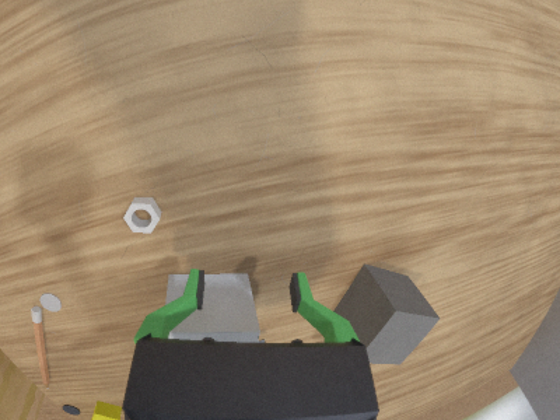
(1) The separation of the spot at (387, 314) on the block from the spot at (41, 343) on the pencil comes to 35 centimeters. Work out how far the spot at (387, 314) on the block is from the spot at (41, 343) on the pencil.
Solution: 35 centimeters
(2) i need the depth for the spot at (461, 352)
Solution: 44.3 centimeters
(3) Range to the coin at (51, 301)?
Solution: 22.4 centimeters
